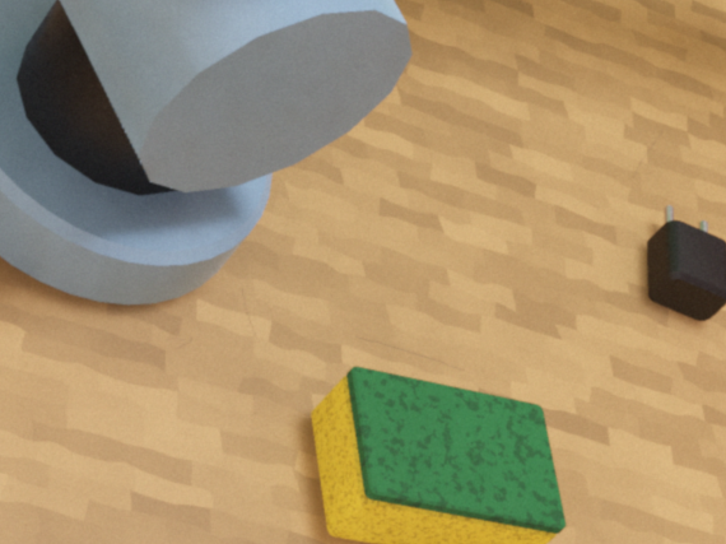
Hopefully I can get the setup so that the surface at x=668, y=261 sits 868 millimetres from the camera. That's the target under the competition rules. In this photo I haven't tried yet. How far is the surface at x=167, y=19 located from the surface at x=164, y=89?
24 millimetres
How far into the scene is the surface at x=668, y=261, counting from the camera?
1158 millimetres
